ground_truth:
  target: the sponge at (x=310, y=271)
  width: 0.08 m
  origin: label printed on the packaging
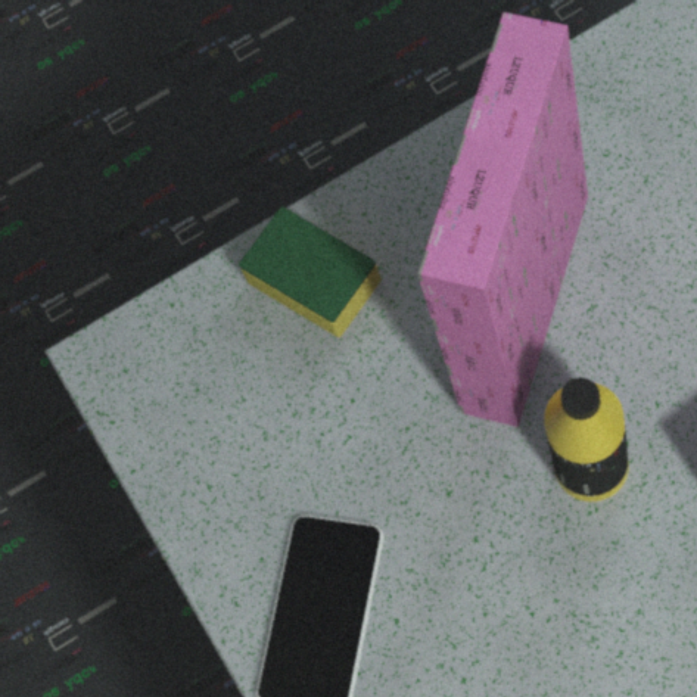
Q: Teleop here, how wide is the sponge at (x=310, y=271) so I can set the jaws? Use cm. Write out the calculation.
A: Actual size = 8.0 cm (from the question)
No estimate is needed, so the answer is 8.0 cm.
